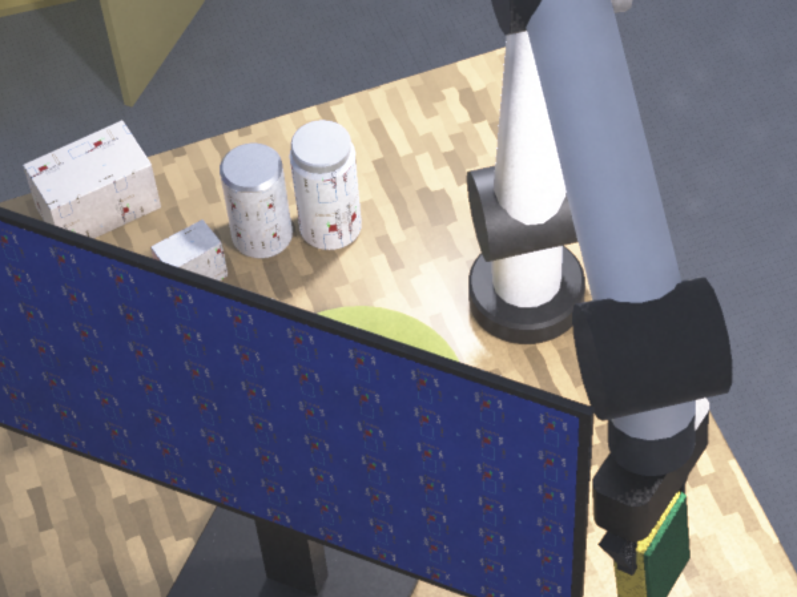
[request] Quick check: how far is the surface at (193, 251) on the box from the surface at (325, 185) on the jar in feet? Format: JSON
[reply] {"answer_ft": 0.5}
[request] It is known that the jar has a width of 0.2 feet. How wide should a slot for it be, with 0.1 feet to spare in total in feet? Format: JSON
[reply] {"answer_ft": 0.3}
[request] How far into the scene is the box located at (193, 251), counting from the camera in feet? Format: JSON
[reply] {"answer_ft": 6.8}
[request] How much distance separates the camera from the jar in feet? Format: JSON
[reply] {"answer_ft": 6.7}
